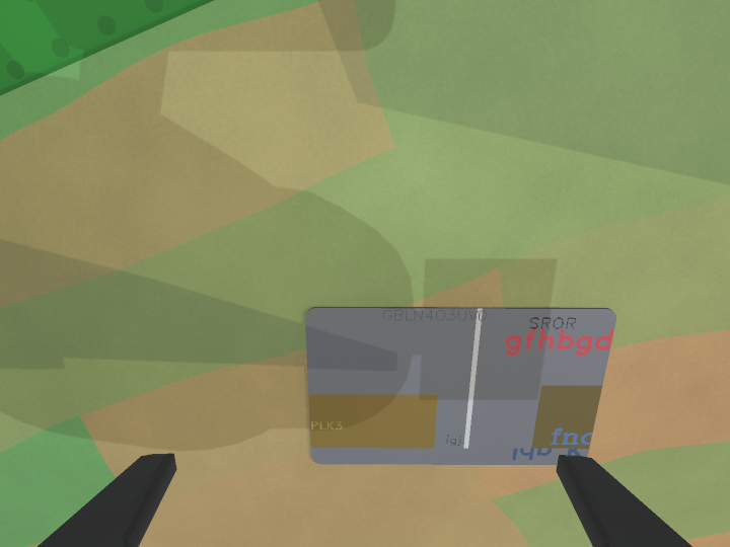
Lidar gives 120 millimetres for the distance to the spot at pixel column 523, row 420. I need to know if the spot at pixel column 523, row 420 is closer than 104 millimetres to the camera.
nope
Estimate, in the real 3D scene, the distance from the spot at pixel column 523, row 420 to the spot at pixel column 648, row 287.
about 42 millimetres
